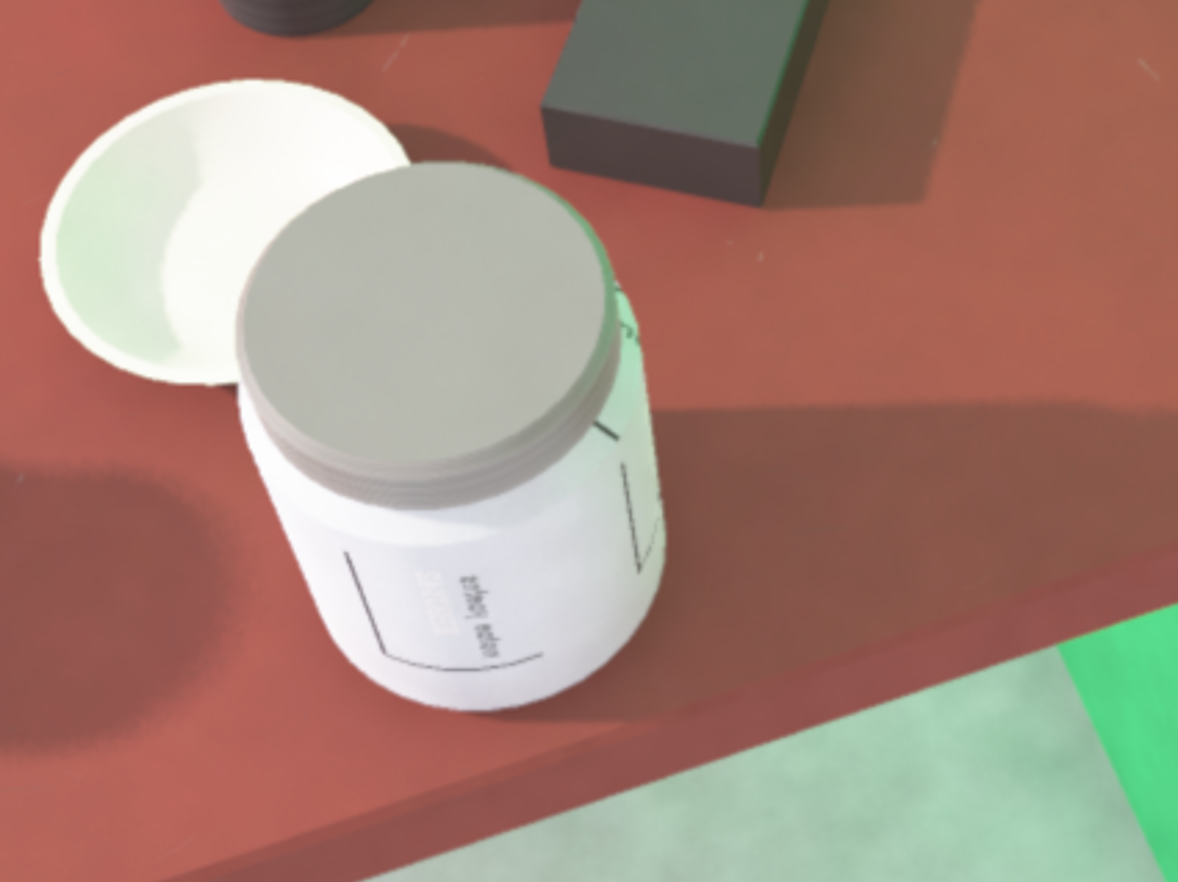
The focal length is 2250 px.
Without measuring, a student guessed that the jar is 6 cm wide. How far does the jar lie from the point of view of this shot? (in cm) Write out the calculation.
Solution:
Real size ≈ 6.9 cm
Edge pixels: (260, 464), (647, 408)
Apparent size = √((647 - 260)² + (464 - 408)²) = 391 px
Depth = focal length · real size / apparent size = 2250 · 6.9 / 391 = 39.7 cm
